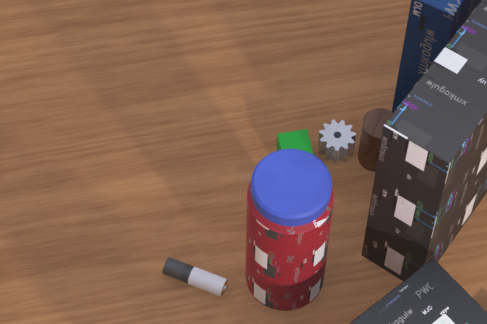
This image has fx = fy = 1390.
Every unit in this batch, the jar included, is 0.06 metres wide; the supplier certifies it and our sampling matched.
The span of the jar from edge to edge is 0.06 metres.
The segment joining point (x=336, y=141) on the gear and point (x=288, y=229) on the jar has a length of 0.19 metres.
